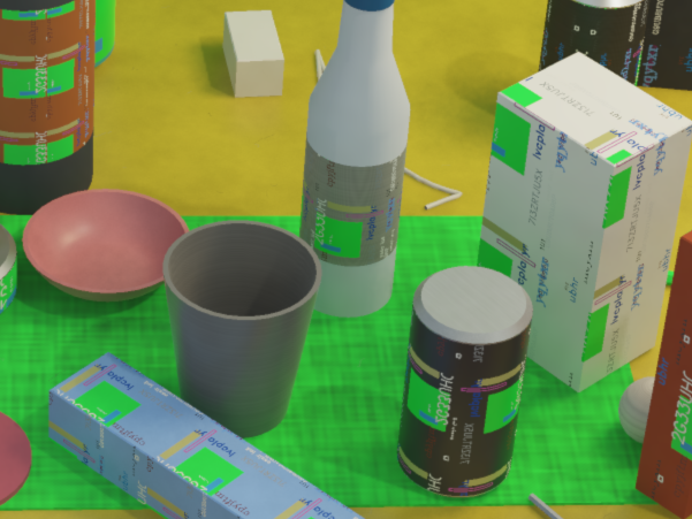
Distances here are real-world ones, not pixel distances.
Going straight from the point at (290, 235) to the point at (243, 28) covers 0.33 metres.
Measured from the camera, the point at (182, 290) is 1.57 metres away.
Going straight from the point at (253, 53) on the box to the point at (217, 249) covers 0.29 metres.
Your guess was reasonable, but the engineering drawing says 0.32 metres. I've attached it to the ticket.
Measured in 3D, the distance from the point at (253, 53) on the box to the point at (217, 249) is 0.32 metres.
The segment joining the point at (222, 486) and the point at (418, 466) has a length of 0.13 metres.
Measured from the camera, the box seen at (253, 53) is 2.01 metres away.
